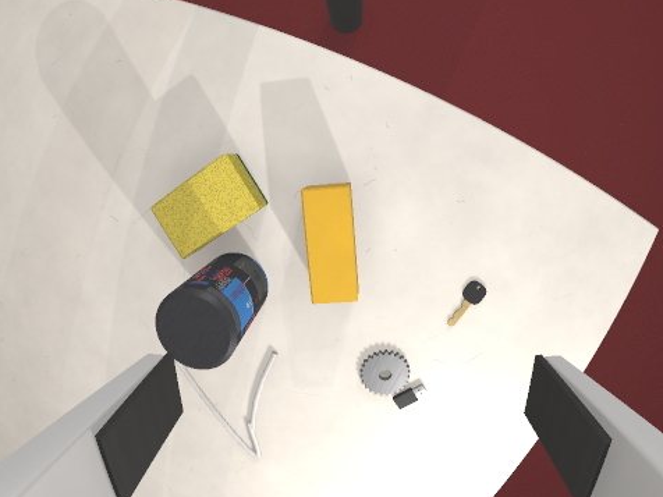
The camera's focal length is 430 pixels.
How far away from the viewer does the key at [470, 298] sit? Approximately 40.5 centimetres.
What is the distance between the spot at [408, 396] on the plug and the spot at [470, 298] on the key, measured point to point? Approximately 12.1 centimetres.
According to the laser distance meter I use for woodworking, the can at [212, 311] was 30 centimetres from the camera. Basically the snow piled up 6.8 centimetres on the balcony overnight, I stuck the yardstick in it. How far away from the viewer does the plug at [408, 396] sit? Approximately 43.3 centimetres.
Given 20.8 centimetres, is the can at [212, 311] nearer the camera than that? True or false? False.
